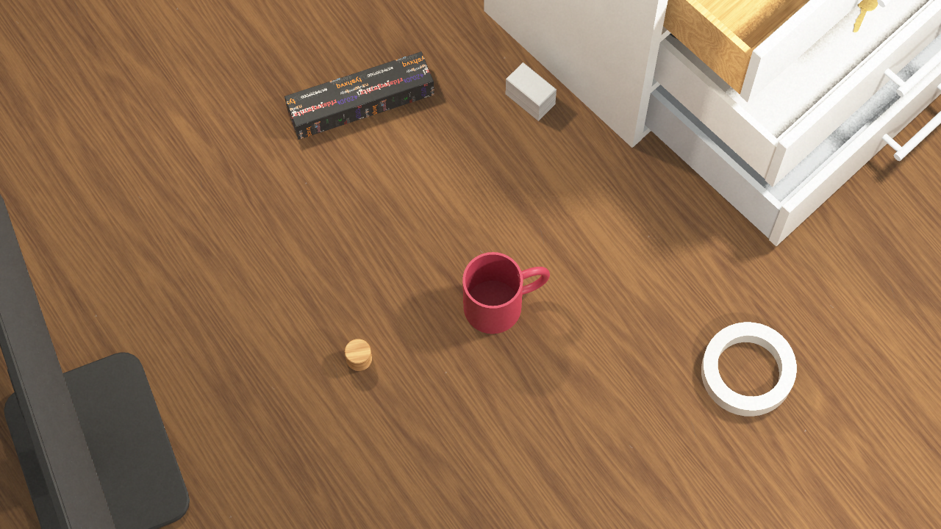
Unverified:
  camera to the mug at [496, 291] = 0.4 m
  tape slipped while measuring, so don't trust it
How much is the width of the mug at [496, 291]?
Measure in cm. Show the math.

Distance ≈ 212.8 cm
Opposite edges: (467, 265), (521, 306)
Apparent size = √((521 - 467)² + (306 - 265)²) = 68 px
Focal length ≈ 1810 px
Physical size = distance · apparent size / focal length = 212.8 · 68 / 1810 = 8.0 cm
